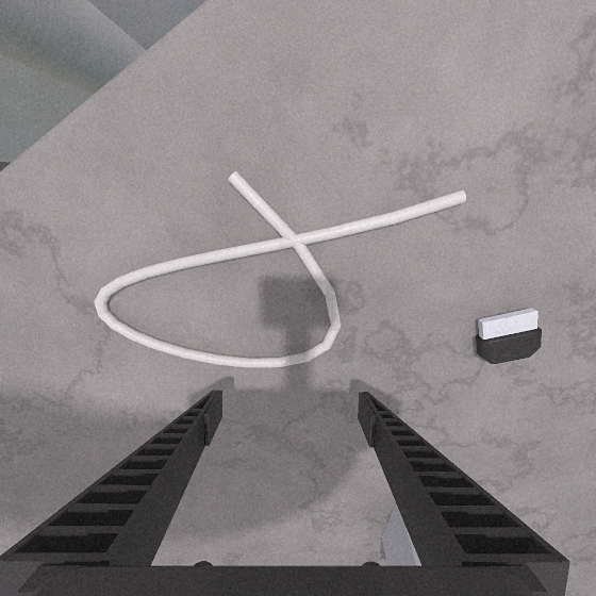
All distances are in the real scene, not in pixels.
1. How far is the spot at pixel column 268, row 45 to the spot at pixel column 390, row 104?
6 cm
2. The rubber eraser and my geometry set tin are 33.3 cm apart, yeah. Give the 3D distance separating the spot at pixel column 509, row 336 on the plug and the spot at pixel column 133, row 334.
21.9 cm
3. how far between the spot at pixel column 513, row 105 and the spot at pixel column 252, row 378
19.9 cm
